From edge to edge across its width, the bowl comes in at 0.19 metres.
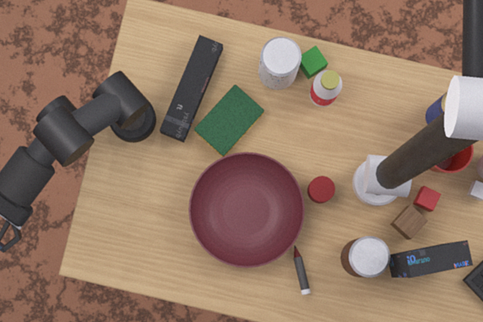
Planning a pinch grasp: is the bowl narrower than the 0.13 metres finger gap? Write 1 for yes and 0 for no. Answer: 0
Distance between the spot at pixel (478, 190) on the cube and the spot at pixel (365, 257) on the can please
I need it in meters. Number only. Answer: 0.25
